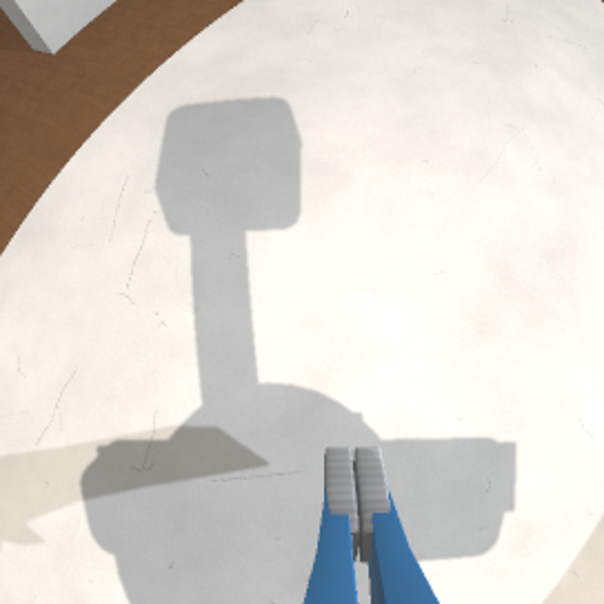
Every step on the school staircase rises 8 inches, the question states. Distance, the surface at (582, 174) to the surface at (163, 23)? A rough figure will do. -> Looks like 64 inches.
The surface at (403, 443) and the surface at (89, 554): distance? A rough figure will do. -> Just about 5 inches.
